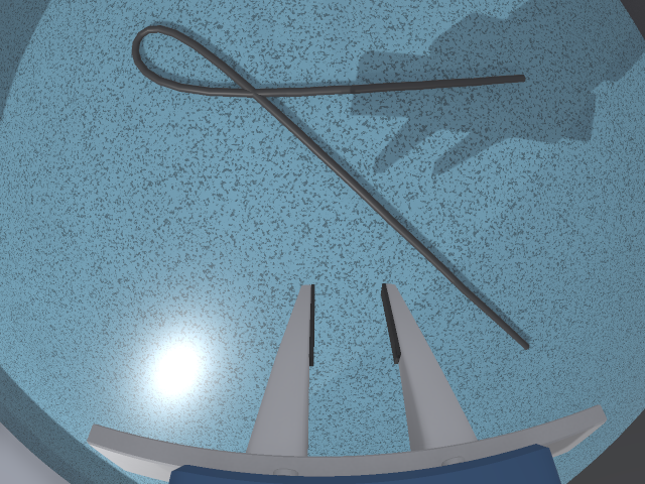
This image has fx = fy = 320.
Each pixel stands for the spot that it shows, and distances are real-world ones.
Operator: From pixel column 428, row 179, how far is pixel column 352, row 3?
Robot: 9.8 cm
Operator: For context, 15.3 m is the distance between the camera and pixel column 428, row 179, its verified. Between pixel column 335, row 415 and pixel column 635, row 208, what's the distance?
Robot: 26.3 cm
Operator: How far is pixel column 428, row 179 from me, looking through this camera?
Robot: That 15.3 m doesn't fit this picture. I'd estimate 15.3 cm.
